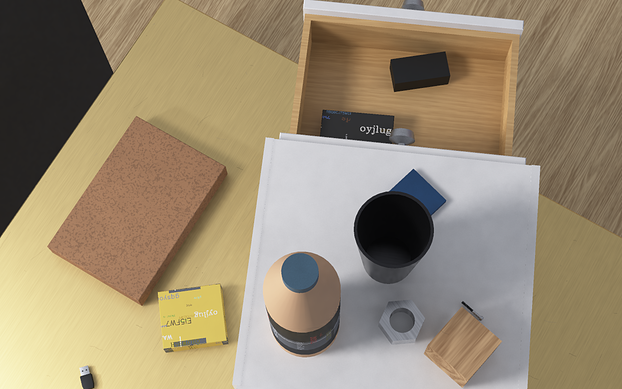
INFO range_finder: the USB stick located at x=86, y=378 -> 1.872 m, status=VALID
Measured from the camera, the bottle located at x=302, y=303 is 1.142 m away.
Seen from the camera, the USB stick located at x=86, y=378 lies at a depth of 1.872 m.
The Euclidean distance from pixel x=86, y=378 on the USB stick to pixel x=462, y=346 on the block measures 0.806 m.
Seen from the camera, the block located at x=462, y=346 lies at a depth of 1.286 m.
